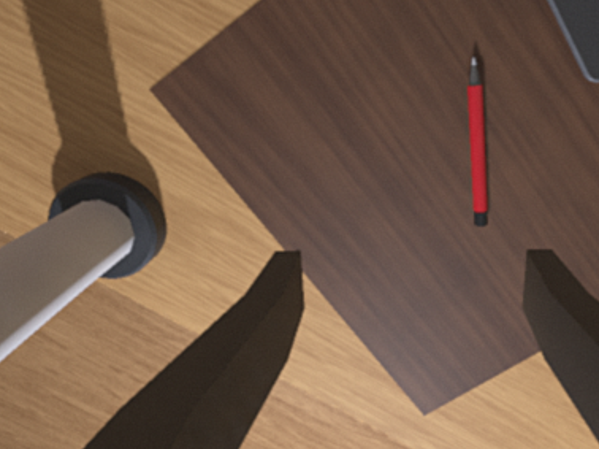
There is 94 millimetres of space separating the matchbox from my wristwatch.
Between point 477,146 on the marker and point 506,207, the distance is 62 millimetres.
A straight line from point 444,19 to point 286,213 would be 203 millimetres long.
